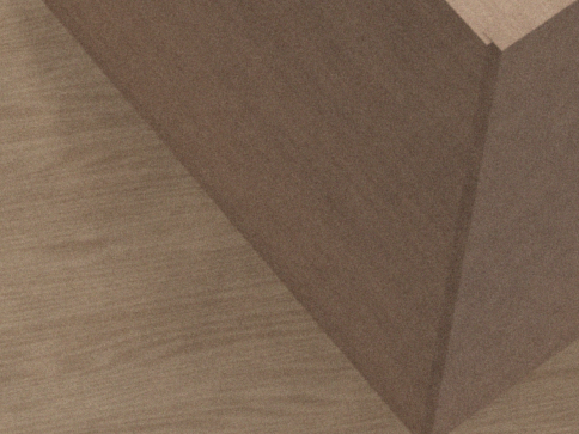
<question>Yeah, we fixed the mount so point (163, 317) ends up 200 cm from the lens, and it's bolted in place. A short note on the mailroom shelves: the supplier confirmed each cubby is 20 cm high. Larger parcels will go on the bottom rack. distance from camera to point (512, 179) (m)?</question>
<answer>1.65 m</answer>
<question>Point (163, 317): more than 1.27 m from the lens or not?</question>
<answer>yes</answer>
